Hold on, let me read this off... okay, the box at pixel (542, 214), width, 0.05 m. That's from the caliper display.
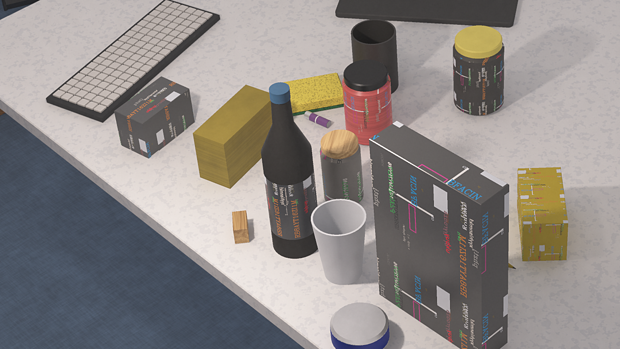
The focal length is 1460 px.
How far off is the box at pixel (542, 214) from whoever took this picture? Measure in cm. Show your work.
Physical size = 5.0 cm (from the question)
Endpoints: (518, 215), (566, 213)
Size in the image = sqrt((566 - 518)^2 + (215 - 213)^2) = 48 px
Distance from the camera = focal length * physical size / size in the image = 1460 * 5.0 / 48 = 152.1 cm
